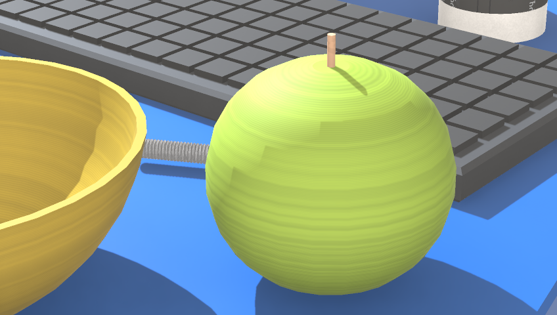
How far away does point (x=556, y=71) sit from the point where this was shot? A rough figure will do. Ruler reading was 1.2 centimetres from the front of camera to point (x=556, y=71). Roughly 54 centimetres. The 1.2 centimetres figure must have the wrong number or unit.
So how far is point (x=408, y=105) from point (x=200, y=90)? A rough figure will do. About 17 centimetres apart.
